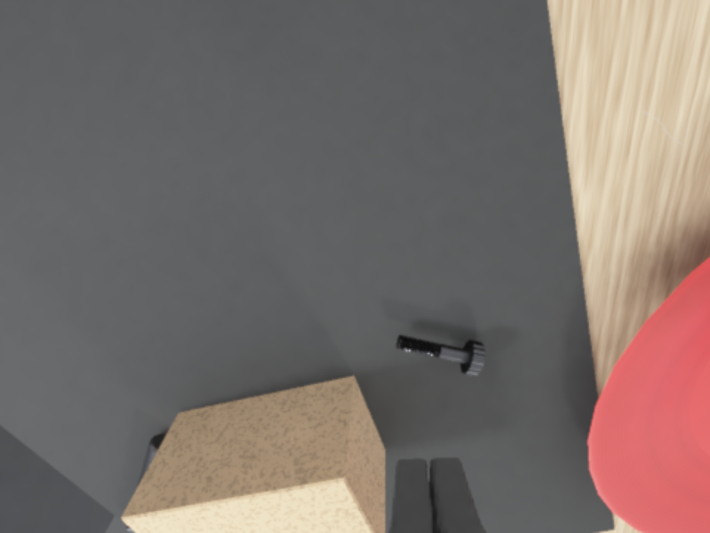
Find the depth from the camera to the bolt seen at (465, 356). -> 162 millimeters
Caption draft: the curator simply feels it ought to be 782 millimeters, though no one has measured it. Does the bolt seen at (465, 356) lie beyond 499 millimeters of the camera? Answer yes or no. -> No
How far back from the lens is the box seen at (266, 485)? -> 146 millimeters
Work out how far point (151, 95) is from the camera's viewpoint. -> 134 millimeters
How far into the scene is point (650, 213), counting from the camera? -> 140 millimeters
